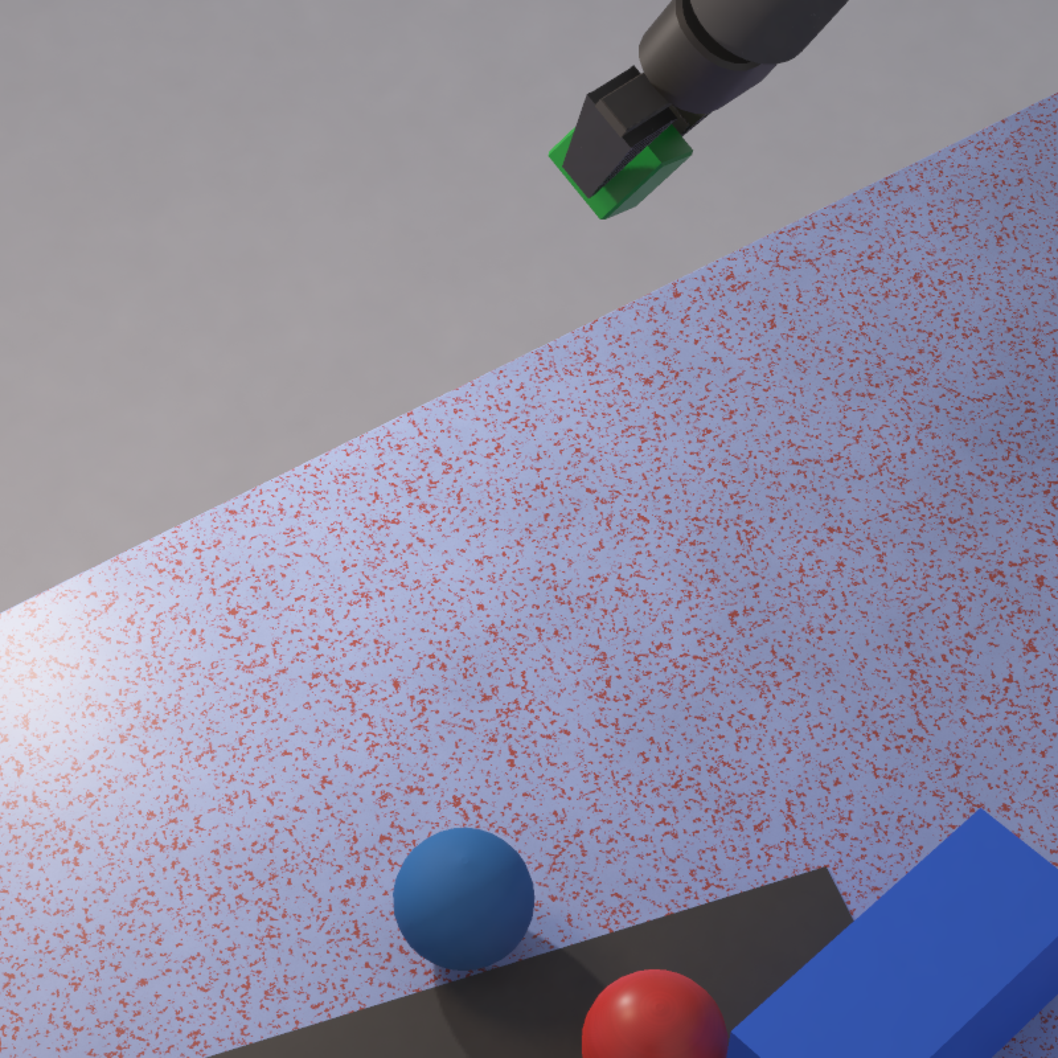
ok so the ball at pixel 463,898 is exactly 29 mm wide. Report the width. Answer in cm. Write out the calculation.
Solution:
Real size: about 2.9 cm (given)
There's nothing to calculate: the width is 2.9 cm.
